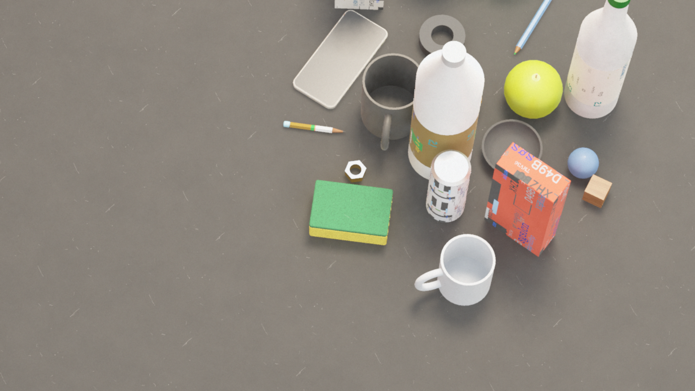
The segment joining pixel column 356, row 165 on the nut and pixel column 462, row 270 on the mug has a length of 0.21 m.
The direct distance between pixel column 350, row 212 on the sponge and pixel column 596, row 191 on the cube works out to 0.34 m.
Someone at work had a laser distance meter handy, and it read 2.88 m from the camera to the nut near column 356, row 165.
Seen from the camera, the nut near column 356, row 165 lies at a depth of 2.88 m.
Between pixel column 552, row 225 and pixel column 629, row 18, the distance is 0.29 m.
